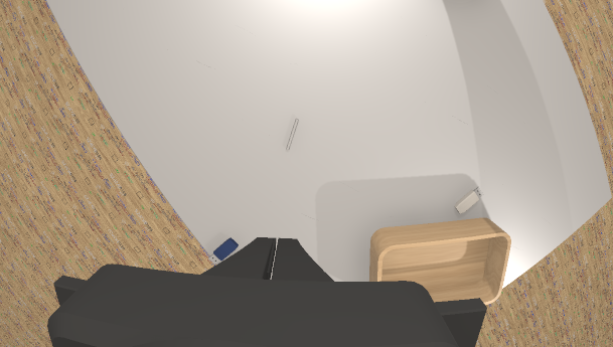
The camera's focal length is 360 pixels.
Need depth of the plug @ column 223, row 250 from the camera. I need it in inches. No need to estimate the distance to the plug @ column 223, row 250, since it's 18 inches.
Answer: 18 inches
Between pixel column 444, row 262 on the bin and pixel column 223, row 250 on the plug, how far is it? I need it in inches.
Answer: About 11.9 inches
